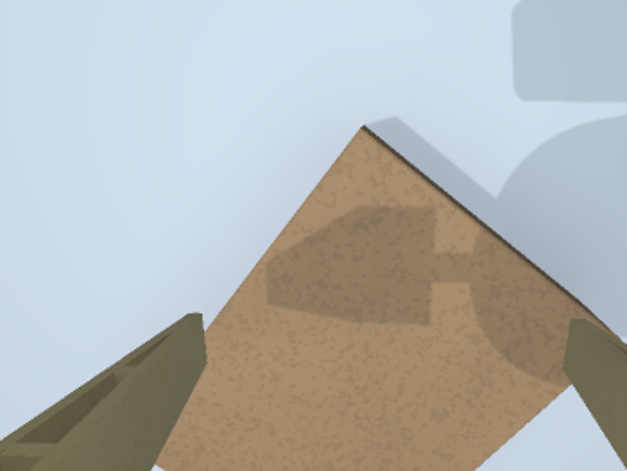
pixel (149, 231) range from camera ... 7.2 in
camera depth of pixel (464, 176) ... 6.3 in
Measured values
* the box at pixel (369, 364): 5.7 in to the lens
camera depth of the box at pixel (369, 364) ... 5.7 in
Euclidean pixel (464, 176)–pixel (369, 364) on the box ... 2.9 in
